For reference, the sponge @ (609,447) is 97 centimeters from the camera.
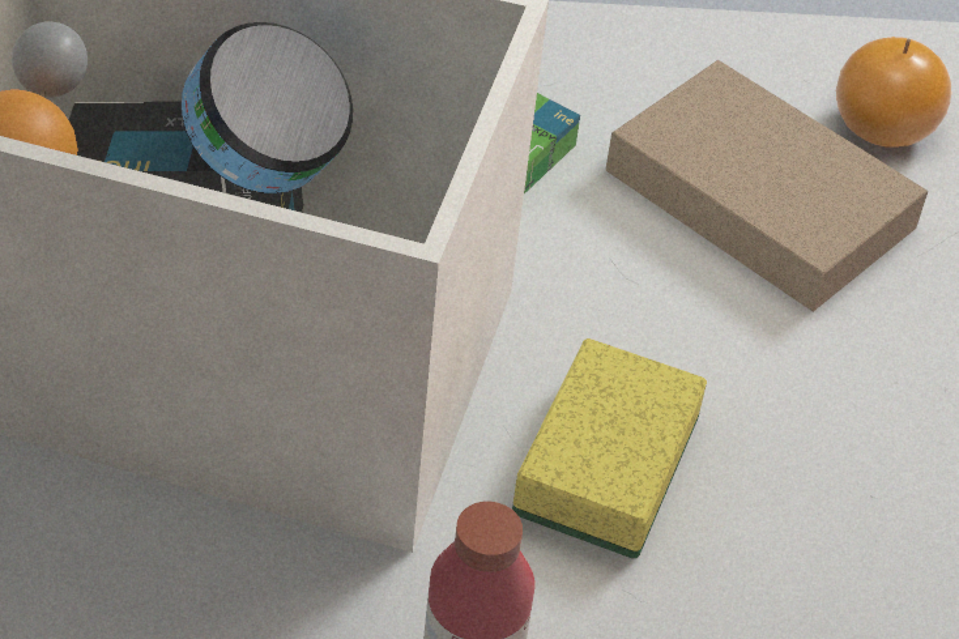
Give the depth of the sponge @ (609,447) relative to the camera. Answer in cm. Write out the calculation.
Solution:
Distance from the camera = 97.0 cm (given)
There's nothing to calculate: the depth is 97.0 cm.
